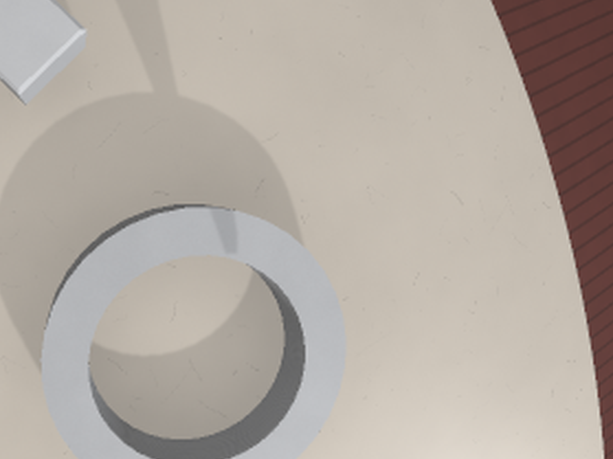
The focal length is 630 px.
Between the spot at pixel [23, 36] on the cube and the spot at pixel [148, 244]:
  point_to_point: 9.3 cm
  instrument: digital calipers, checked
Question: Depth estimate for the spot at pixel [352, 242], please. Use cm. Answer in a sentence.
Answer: The distance between the lens and the spot at pixel [352, 242] is 29.8 cm.

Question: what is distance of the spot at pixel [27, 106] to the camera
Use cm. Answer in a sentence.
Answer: The camera is separated from the spot at pixel [27, 106] by 24.2 cm.

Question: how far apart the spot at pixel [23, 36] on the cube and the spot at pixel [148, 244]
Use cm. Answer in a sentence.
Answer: Measured in 3D, the distance from the spot at pixel [23, 36] on the cube to the spot at pixel [148, 244] is 9.3 cm.

